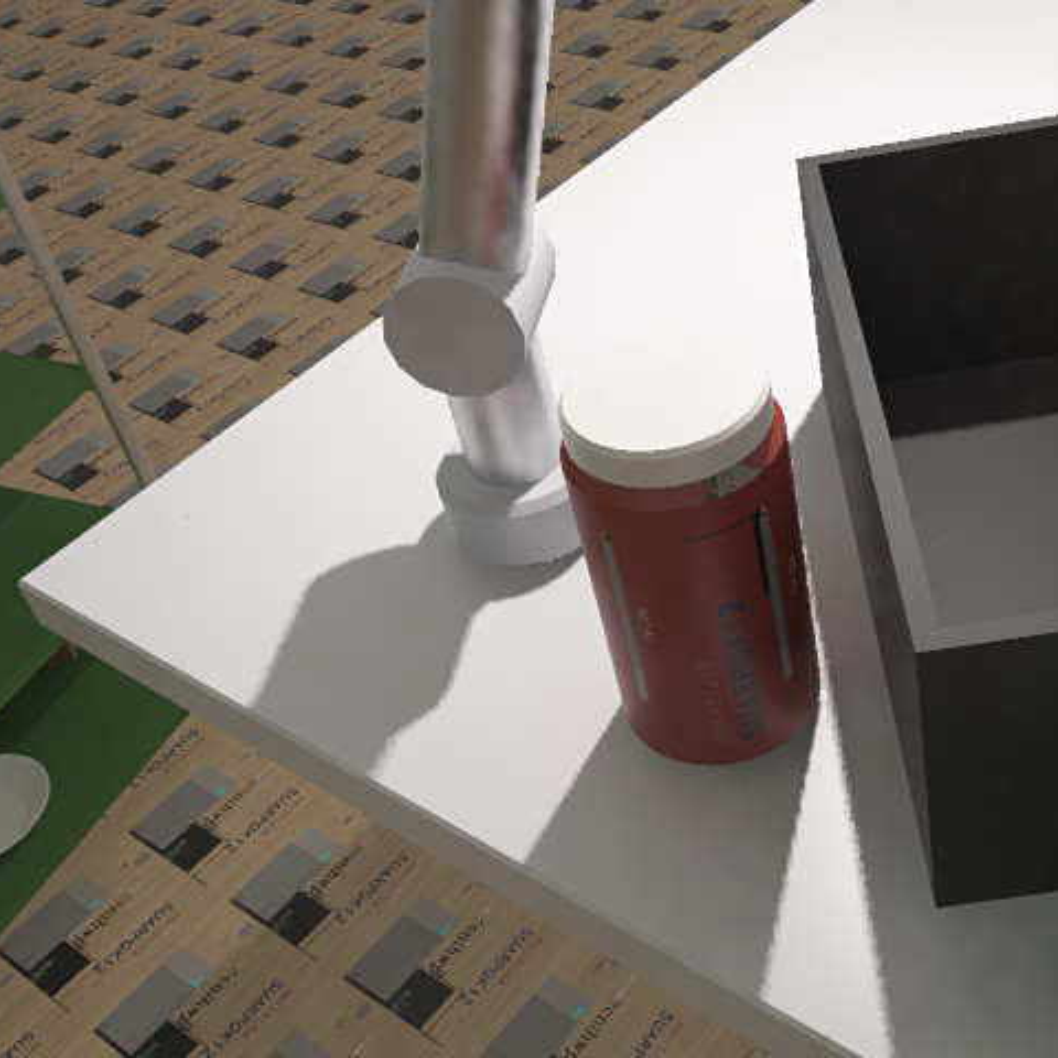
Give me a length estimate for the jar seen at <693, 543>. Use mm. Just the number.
157
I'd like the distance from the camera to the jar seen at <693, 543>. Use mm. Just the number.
495
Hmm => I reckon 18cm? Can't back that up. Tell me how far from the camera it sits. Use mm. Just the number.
495
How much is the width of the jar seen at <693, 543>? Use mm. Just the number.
73
